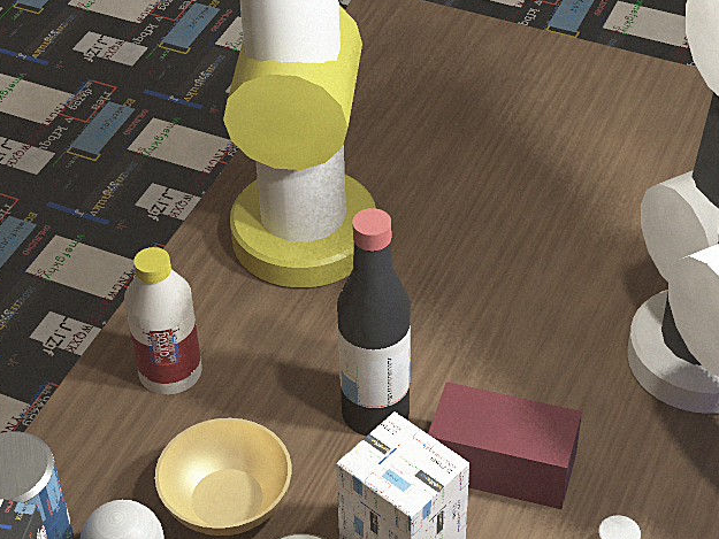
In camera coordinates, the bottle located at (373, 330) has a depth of 1237 mm.
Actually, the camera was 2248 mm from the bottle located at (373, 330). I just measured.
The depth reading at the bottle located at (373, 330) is 2248 mm.
